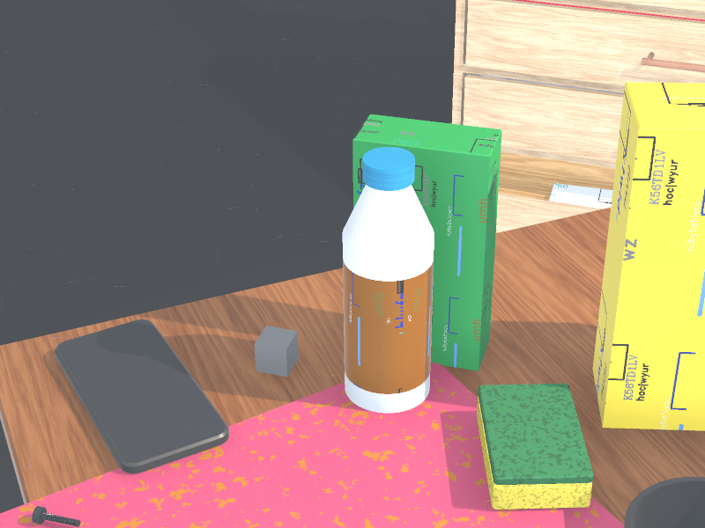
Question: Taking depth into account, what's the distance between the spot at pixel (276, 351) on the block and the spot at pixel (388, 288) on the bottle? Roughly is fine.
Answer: about 4 in

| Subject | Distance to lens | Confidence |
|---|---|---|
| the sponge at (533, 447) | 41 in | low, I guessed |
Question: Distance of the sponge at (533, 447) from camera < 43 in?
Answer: yep

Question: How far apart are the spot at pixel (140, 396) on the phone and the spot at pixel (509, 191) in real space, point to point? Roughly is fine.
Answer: about 57 in

